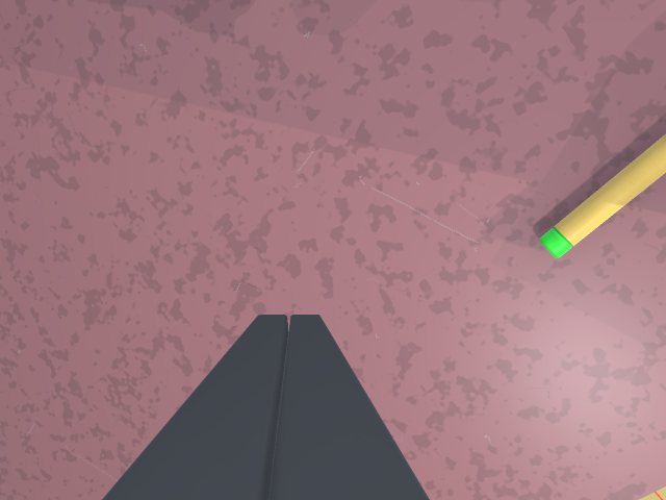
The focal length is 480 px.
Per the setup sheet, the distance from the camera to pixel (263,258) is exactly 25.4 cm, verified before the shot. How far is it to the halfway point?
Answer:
That comes to 12.7 cm.
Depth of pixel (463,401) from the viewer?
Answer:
The distance from the camera to pixel (463,401) is 24.6 cm.
